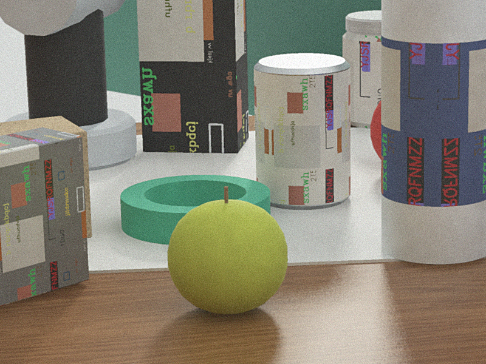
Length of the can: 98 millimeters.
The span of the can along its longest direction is 98 millimeters.
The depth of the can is 894 millimeters.
